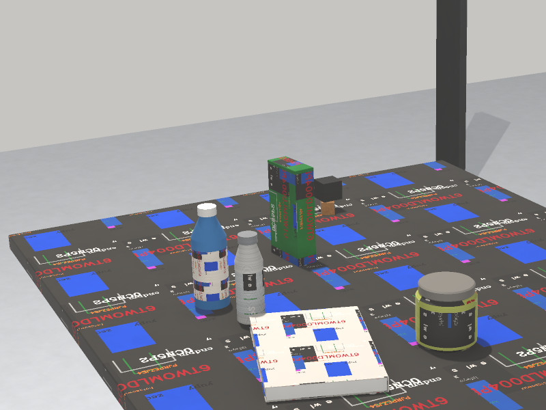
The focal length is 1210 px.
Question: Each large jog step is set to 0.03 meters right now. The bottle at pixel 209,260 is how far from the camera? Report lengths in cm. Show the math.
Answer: Actual size ≈ 17.0 cm
Endpoints: (206, 203), (212, 309)
Apparent size = sqrt((212 - 206)^2 + (309 - 203)^2) = 106 px
Depth = focal length * actual size / apparent size = 1210 * 17.0 / 106 = 194.1 cm
